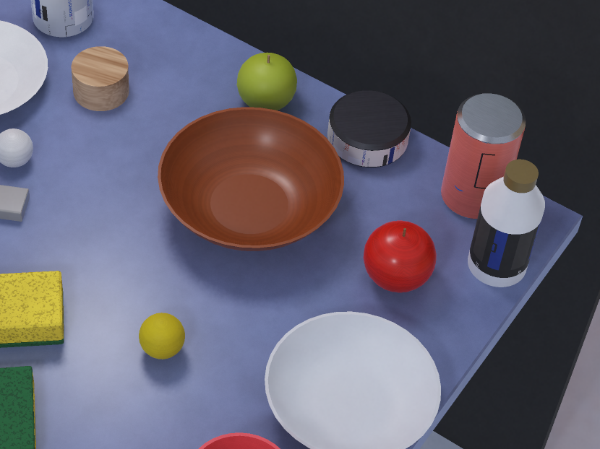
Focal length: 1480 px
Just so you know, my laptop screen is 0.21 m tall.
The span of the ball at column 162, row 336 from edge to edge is 0.04 m.
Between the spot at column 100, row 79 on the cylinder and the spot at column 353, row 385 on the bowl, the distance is 0.44 m.
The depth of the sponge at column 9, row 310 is 1.37 m.
